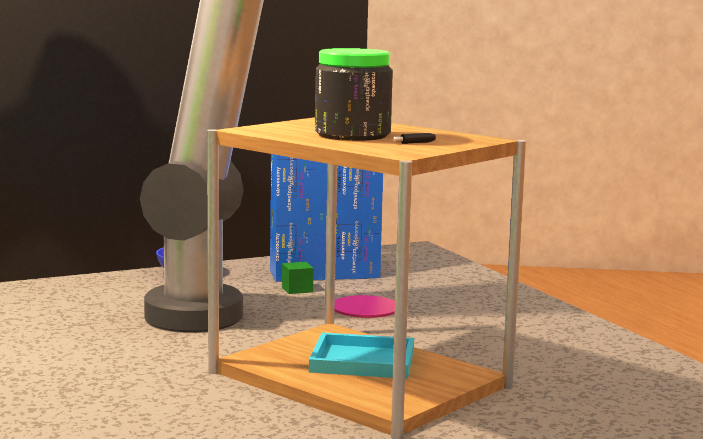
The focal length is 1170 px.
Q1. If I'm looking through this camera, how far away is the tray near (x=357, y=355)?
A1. 143 centimetres

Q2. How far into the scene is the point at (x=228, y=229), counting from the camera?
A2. 223 centimetres

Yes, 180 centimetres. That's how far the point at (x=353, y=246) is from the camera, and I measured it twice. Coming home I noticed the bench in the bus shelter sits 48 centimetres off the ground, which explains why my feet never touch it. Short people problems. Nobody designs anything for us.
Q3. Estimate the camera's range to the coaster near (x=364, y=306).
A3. 166 centimetres

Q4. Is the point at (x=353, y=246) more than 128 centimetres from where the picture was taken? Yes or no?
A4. Yes

